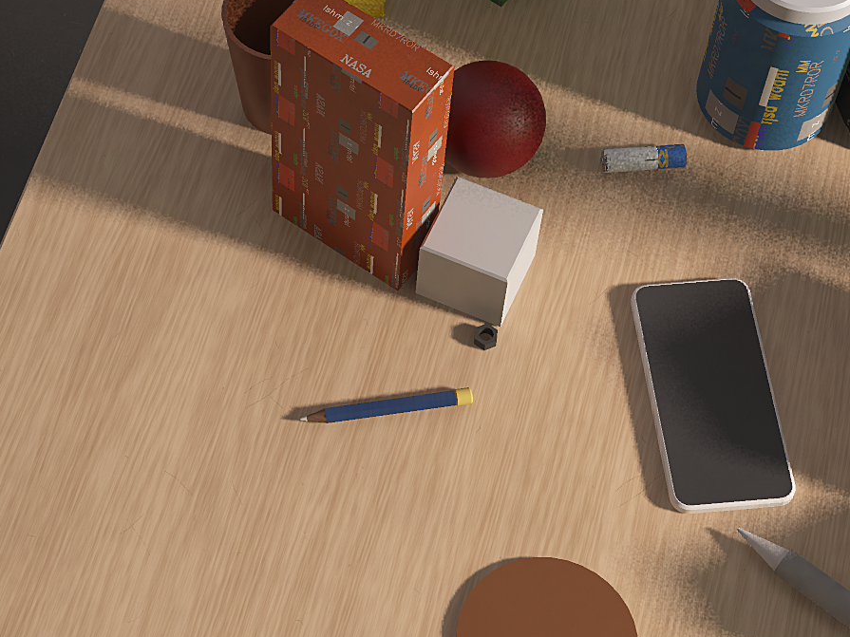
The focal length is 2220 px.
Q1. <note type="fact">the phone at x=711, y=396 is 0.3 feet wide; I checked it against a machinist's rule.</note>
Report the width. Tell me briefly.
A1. I'll go with the given 0.3 feet.

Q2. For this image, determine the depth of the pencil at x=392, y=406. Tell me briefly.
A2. Depth: 5.3 feet.

